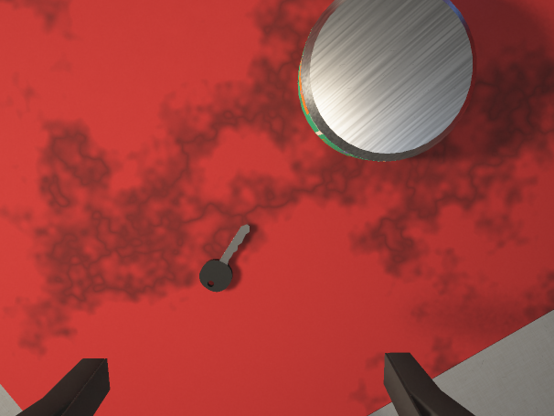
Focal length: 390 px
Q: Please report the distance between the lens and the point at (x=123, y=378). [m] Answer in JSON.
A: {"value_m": 0.25}
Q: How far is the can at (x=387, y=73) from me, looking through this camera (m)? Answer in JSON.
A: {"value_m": 0.188}
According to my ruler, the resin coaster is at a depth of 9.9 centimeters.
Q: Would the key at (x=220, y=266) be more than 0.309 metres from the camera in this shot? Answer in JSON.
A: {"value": false}
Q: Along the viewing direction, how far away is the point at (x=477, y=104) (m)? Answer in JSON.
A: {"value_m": 0.224}
